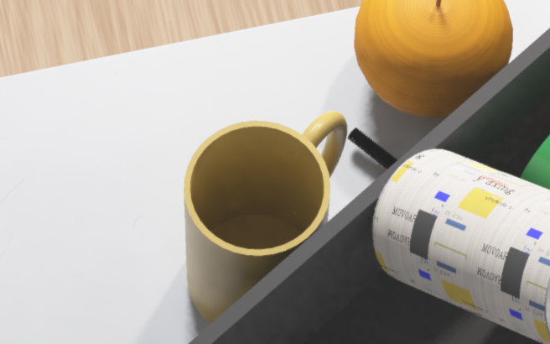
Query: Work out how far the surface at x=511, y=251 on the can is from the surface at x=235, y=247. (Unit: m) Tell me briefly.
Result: About 0.14 meters, straight-line.
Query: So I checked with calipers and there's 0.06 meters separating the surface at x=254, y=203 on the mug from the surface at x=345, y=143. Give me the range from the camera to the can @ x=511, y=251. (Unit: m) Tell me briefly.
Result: The camera is 1.33 meters from the can @ x=511, y=251.
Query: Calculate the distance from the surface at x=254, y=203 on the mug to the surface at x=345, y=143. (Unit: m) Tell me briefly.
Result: It comes to 0.06 meters.
